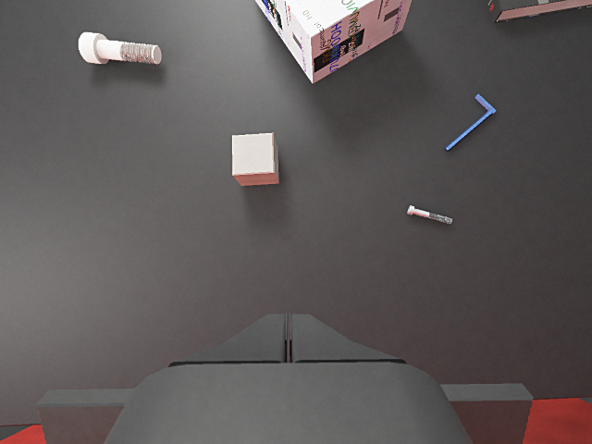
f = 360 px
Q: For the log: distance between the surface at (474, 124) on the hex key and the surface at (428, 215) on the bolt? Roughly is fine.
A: 11 centimetres
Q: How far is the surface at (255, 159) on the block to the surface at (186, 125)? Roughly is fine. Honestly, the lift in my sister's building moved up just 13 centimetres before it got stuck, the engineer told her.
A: 11 centimetres
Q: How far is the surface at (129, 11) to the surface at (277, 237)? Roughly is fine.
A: 33 centimetres
